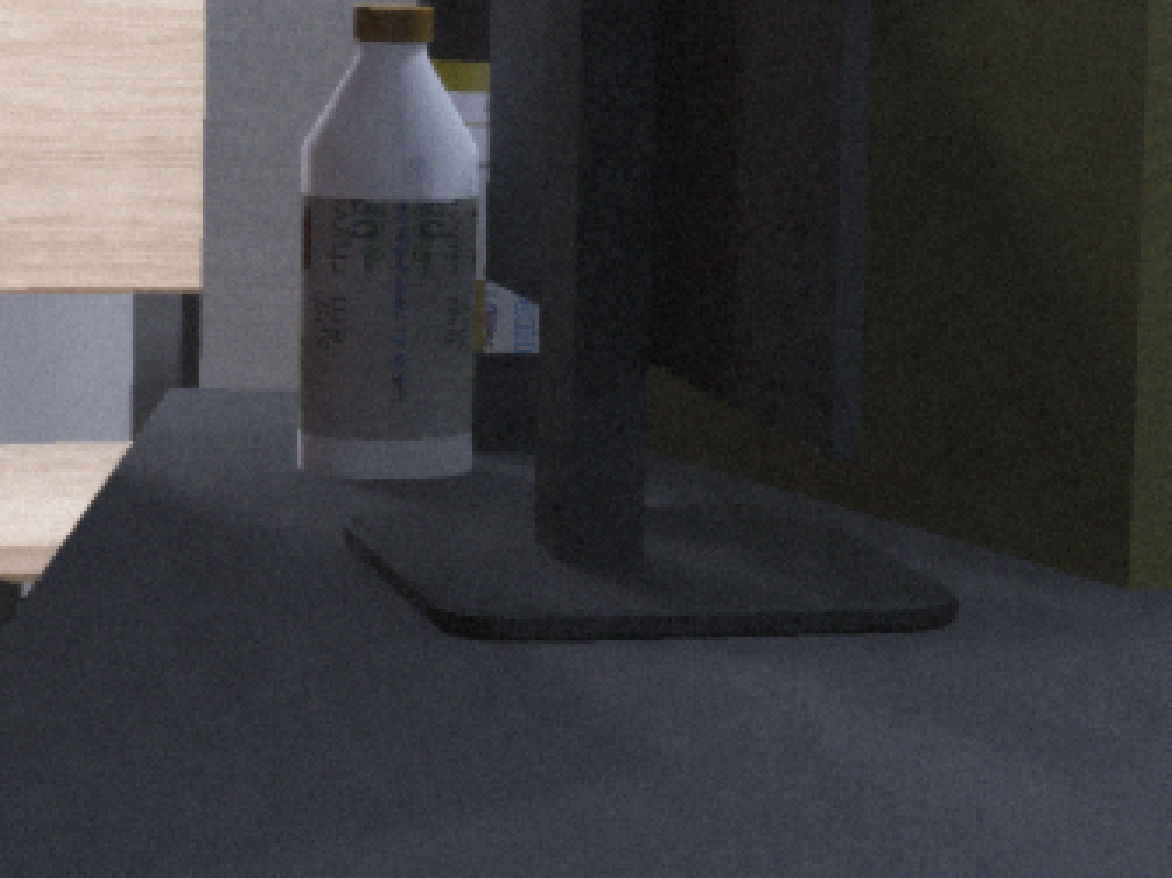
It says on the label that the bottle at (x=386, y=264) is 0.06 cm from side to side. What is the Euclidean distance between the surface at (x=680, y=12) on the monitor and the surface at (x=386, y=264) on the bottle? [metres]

0.33m

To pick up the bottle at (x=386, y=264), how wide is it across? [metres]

It looks closer to 0.06m, so I'd double-check that 0.06 cm.

